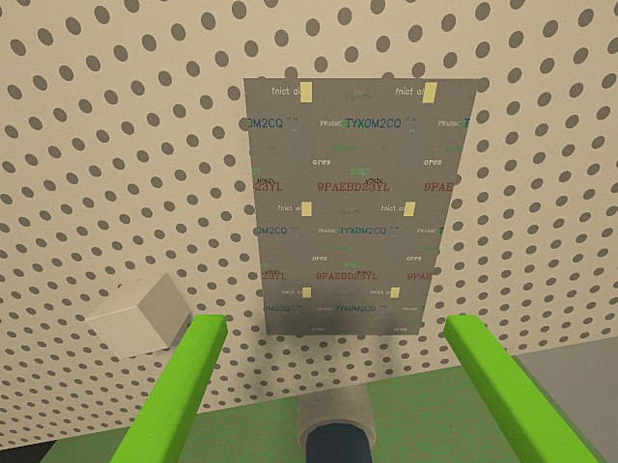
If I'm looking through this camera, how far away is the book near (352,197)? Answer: 179 mm
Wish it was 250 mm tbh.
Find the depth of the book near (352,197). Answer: 179 mm
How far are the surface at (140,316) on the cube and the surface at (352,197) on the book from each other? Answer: 173 mm
